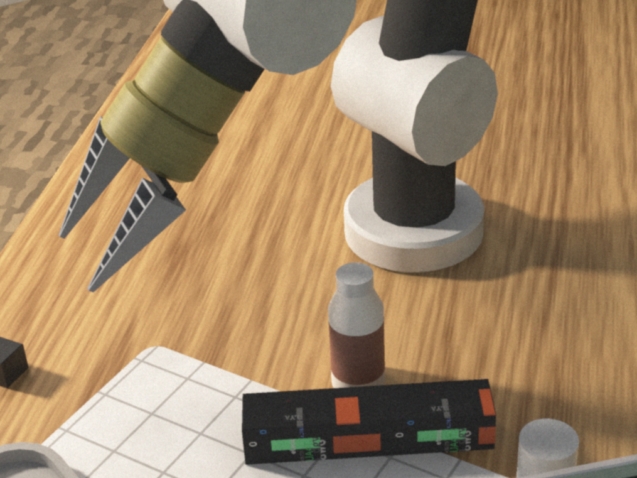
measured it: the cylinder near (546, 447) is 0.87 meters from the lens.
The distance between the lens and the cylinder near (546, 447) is 0.87 meters.
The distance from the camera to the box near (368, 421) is 0.924 meters.
